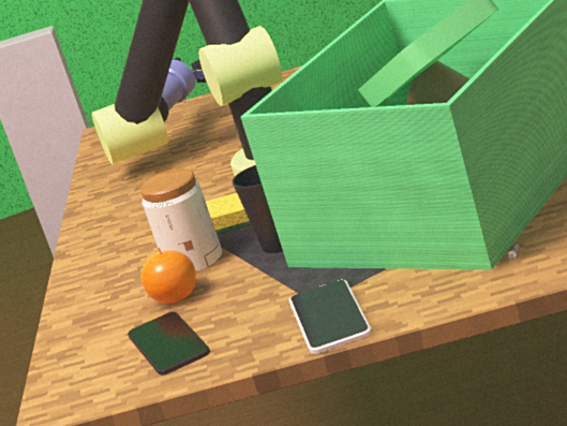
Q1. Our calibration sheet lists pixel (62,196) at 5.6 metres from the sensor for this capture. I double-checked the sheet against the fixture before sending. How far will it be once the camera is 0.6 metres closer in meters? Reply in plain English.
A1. That would be 5 metres.

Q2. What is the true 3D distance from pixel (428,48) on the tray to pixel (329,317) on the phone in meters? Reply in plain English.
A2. It comes to 0.5 metres.

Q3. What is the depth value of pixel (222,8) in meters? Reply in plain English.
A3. 3.06 metres from the camera.

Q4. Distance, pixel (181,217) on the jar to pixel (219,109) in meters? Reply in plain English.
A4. It comes to 0.91 metres.

